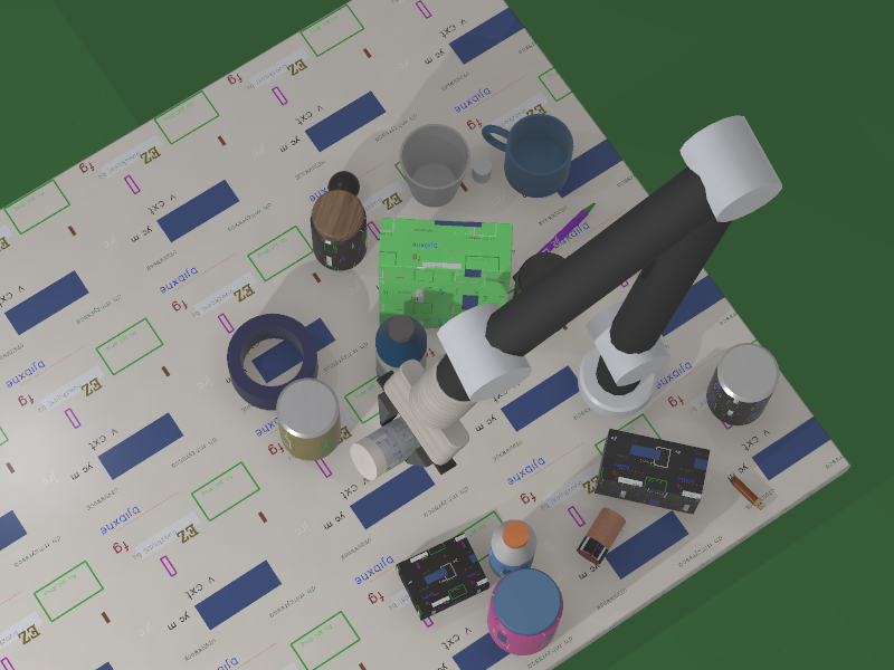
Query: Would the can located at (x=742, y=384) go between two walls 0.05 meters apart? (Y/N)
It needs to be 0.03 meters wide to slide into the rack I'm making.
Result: N.
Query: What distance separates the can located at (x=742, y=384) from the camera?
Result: 2.8 meters.
